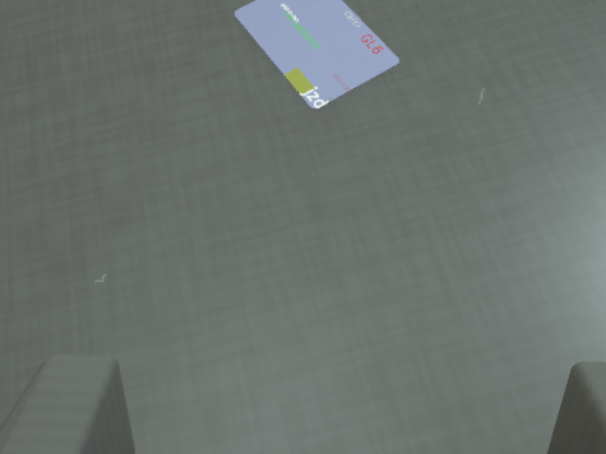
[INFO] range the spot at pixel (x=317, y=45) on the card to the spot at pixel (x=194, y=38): 69 mm.
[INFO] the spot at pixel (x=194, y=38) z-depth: 351 mm.
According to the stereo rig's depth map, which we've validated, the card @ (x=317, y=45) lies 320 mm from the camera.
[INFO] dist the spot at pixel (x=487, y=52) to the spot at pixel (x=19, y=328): 247 mm.
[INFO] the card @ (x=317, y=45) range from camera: 320 mm.
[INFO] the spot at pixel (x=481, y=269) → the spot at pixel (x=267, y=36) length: 162 mm.
